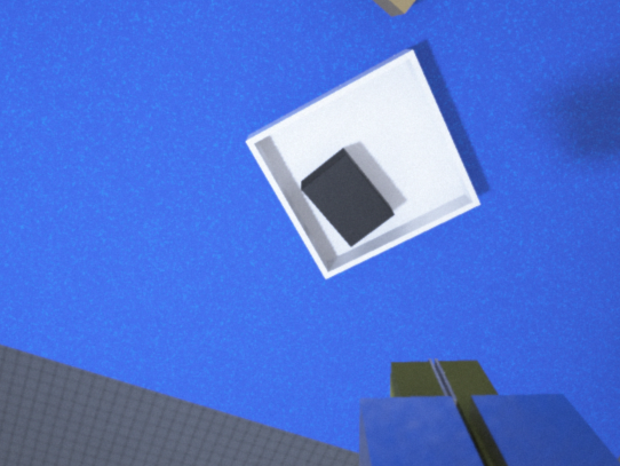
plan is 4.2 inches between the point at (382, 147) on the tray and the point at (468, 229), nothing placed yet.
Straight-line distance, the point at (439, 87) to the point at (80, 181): 8.7 inches.
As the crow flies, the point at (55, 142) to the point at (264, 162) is 5 inches.
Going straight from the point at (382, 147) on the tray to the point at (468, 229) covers 3.1 inches.
